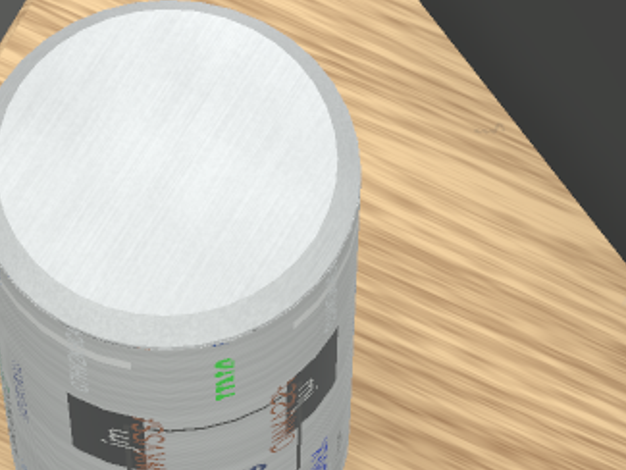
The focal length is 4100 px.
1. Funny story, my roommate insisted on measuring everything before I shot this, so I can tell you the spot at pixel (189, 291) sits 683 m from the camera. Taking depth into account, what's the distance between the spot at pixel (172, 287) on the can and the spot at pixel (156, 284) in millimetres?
3 mm
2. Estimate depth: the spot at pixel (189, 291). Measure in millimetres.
683 m can't be right. It looks like about 683 mm.
